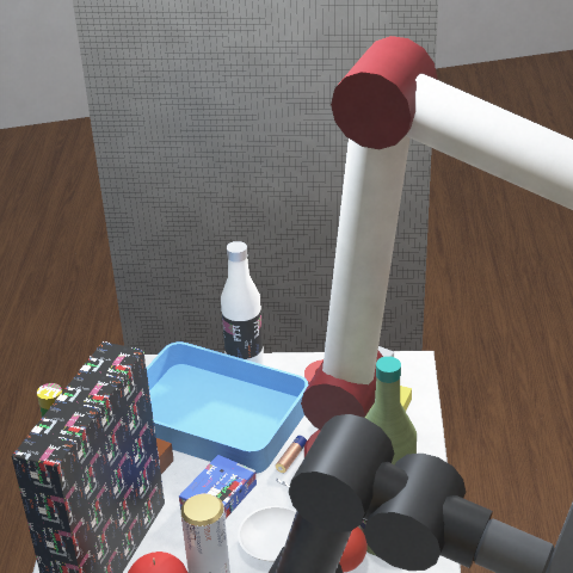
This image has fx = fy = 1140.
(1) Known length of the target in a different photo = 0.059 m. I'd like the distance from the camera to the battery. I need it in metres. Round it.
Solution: 1.6 m
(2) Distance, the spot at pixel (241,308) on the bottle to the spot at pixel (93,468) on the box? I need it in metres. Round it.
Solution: 0.4 m
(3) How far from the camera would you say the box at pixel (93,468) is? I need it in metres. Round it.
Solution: 1.3 m
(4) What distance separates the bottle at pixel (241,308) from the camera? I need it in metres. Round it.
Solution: 1.7 m
